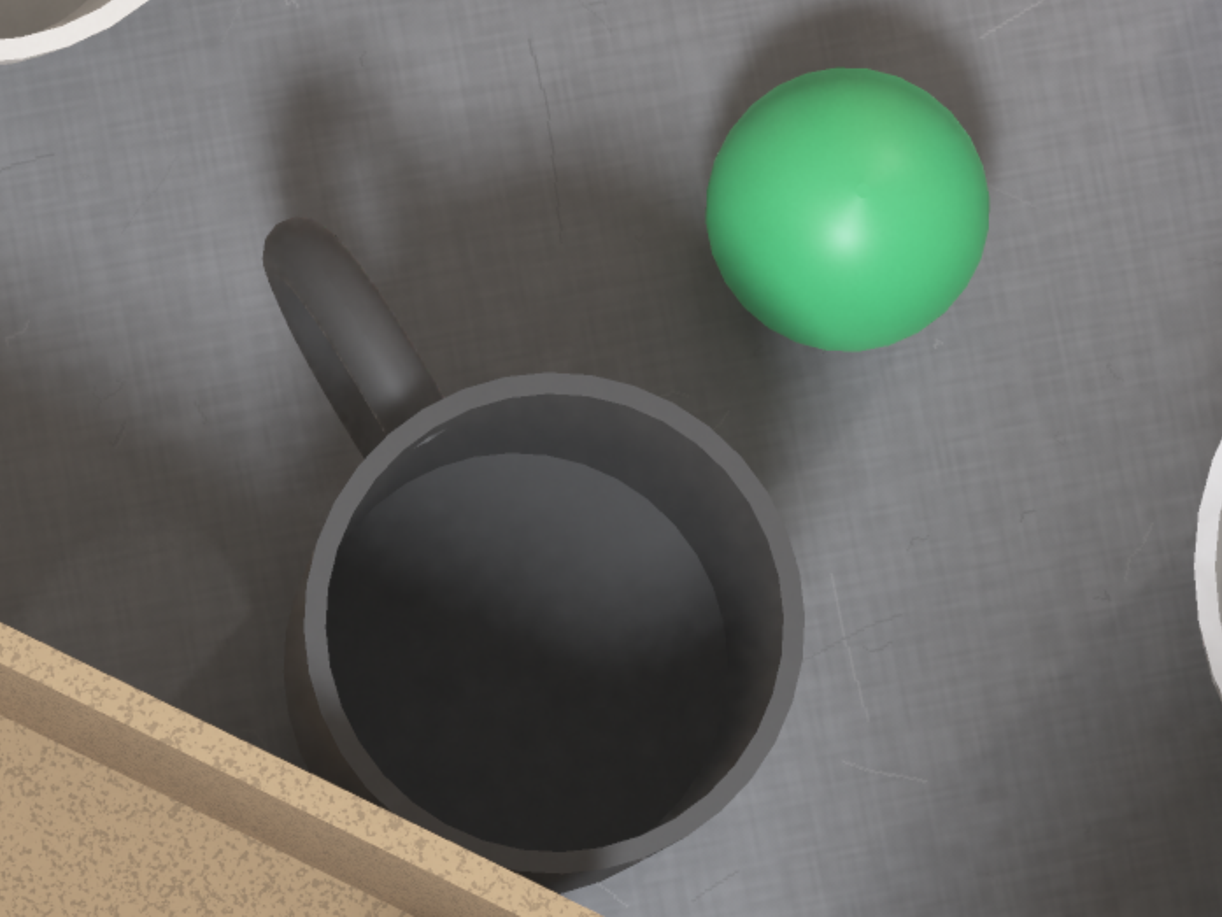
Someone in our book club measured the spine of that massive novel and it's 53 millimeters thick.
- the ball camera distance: 1096 millimeters
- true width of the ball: 42 millimeters
